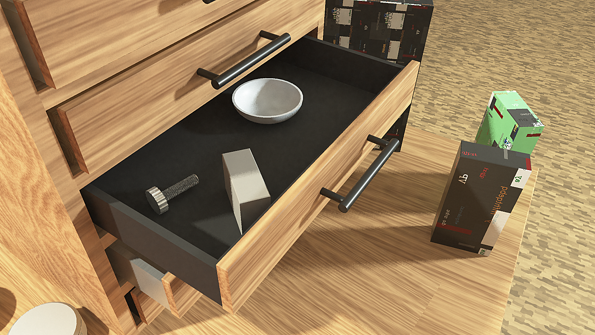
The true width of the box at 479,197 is 93 mm.
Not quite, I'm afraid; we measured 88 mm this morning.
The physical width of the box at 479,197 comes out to 88 mm.
